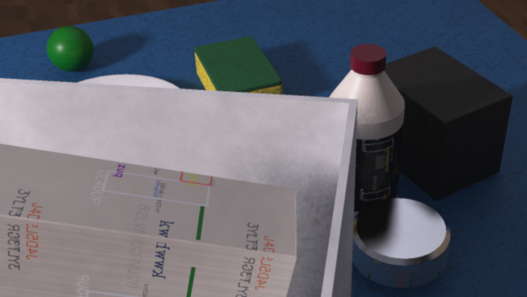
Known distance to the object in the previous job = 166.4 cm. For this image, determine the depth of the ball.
About 92.7 cm from the camera.

